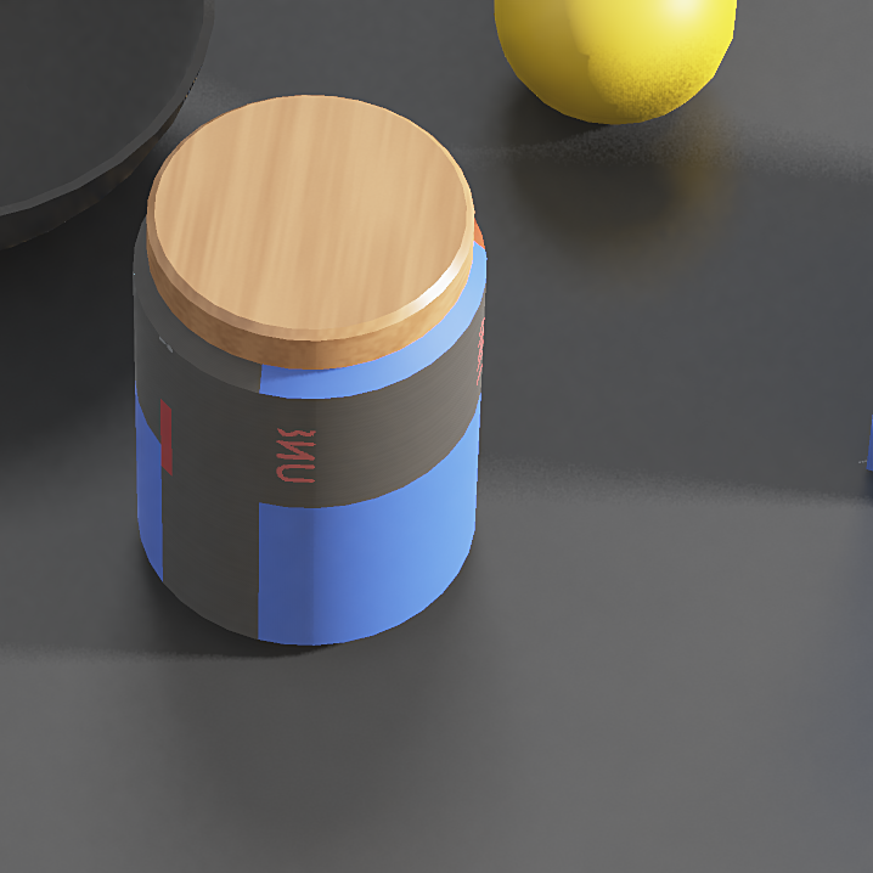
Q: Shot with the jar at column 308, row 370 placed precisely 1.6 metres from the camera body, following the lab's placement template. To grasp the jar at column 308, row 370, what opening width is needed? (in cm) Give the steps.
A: Depth ≈ 160.0 cm (from the question)
Opposite edges: (135, 370), (480, 370)
Apparent size = 480 - 135 = 345 px
Focal length ≈ 6530 px
Actual size = depth * apparent size / focal length = 160.0 * 345 / 6530 = 8.5 cm
